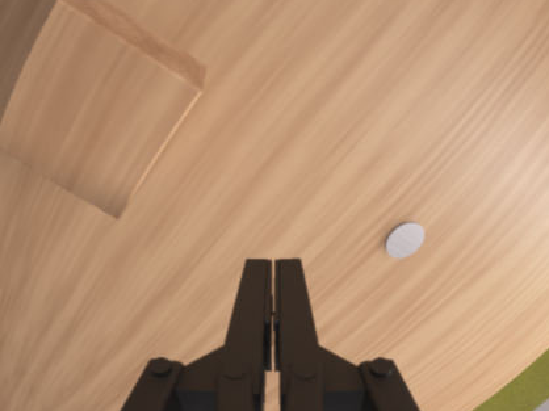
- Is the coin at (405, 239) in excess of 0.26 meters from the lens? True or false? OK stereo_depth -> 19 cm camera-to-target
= False
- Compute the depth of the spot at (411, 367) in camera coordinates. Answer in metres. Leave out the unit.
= 0.268
